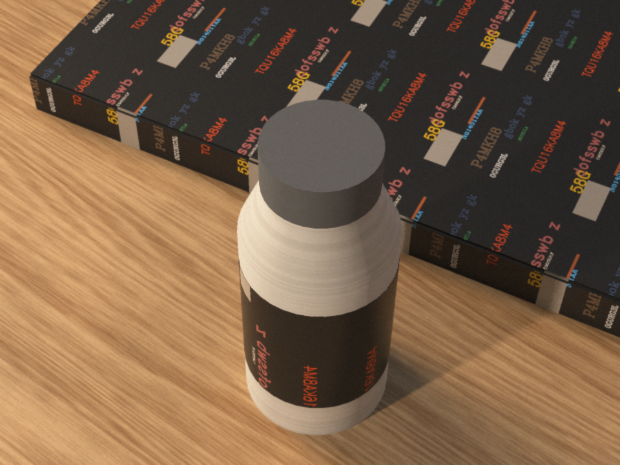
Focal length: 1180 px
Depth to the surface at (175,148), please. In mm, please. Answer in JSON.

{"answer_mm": 402}

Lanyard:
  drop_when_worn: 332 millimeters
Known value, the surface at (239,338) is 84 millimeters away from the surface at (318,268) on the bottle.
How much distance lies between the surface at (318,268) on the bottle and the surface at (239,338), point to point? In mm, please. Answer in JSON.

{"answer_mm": 84}

